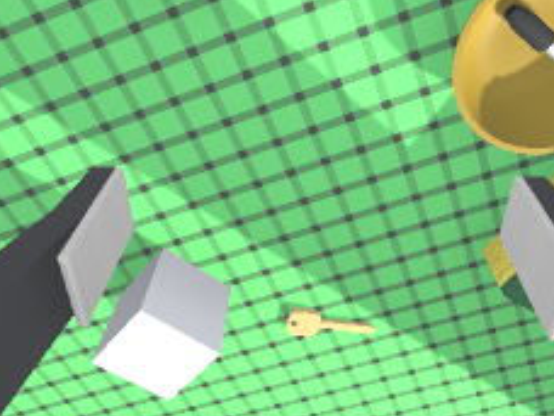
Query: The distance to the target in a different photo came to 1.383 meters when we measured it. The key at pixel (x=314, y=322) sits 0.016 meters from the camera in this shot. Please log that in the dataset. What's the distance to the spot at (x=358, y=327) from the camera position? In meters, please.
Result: 0.306 meters
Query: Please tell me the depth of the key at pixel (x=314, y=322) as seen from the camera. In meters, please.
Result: 0.016 meters can't be right. It looks like about 0.304 meters.
